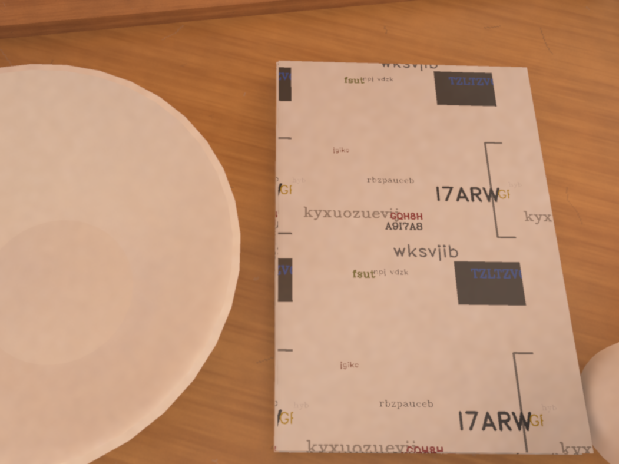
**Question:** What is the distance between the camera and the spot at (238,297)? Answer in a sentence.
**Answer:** The spot at (238,297) sits about 294 millimeters away.

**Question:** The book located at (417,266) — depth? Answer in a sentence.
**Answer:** The book located at (417,266) sits about 296 millimeters away.

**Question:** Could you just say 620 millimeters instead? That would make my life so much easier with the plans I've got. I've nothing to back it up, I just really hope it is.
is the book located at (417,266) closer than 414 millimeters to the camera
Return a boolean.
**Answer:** True

